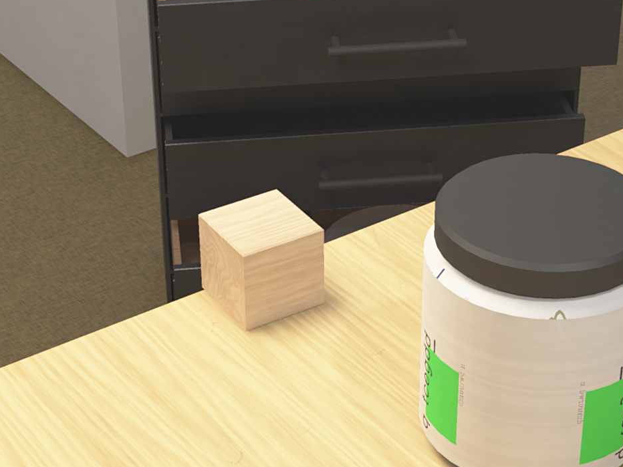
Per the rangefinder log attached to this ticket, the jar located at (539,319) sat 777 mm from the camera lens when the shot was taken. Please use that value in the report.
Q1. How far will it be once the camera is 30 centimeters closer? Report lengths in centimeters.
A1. 47.7

